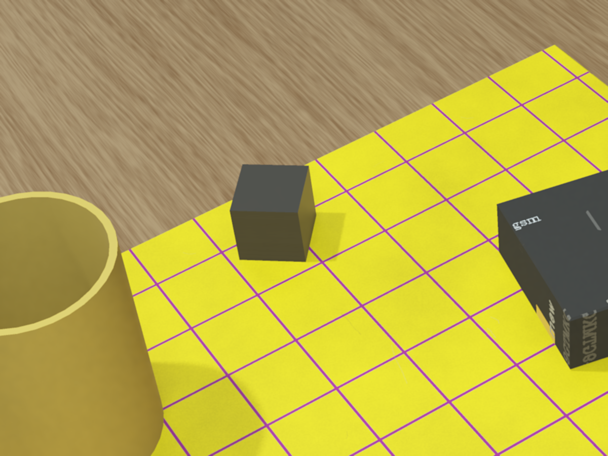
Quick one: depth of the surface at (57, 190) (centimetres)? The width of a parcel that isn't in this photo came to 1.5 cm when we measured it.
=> 184.4
